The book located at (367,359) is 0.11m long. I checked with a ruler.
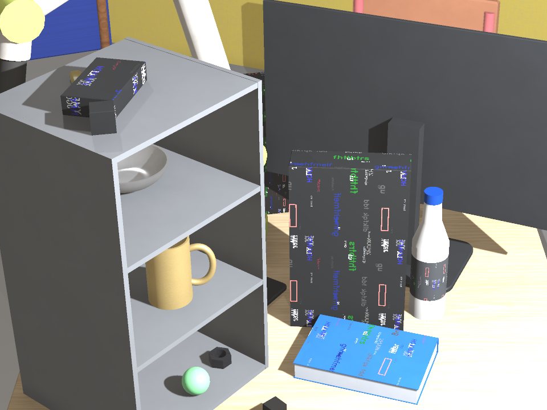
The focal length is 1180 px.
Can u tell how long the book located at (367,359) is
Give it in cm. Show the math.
True size = 11.0 cm, as given
There's nothing to calculate: the length is 11.0 cm.
